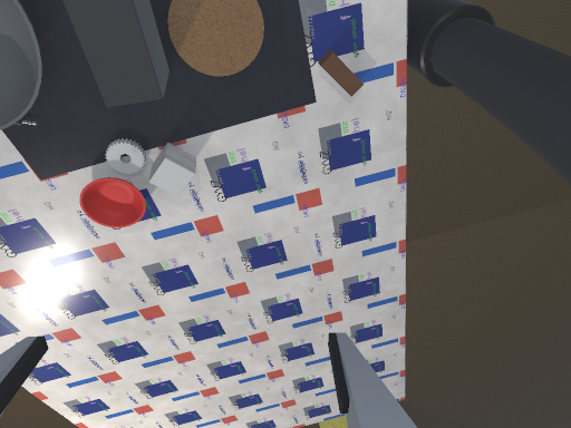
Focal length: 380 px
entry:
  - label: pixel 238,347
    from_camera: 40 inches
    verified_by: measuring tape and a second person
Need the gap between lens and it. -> Based on your figure, 40 inches.
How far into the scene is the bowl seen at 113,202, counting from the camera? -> That's 26.4 inches.
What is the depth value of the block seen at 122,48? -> Depth: 16.9 inches.
